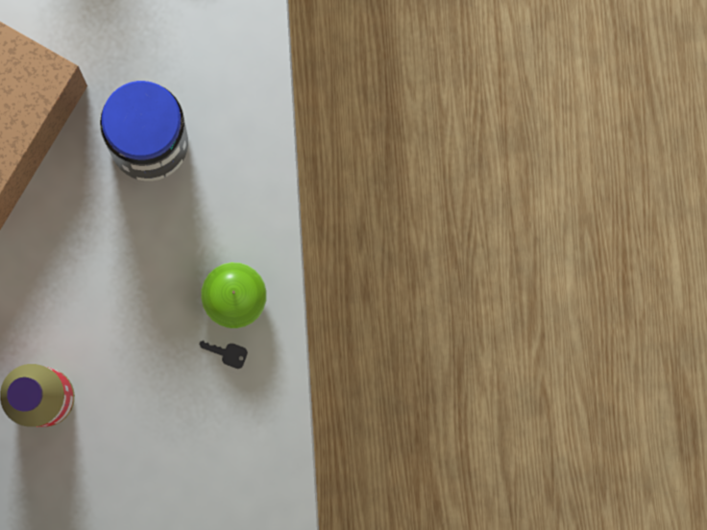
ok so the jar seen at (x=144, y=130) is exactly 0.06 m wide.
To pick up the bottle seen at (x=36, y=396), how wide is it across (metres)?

Approximately 0.04 m.

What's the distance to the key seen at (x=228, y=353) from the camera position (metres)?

Approximately 1.24 m.

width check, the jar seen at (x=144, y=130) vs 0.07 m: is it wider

No.

